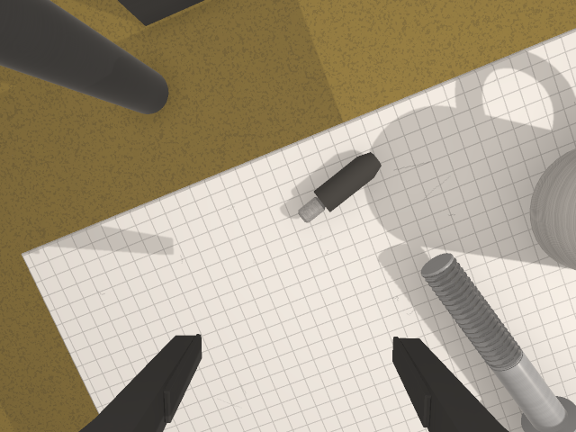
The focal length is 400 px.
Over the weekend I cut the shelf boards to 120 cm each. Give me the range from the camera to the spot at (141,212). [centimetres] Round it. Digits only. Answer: 23
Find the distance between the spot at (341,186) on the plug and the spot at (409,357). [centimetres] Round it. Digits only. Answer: 11
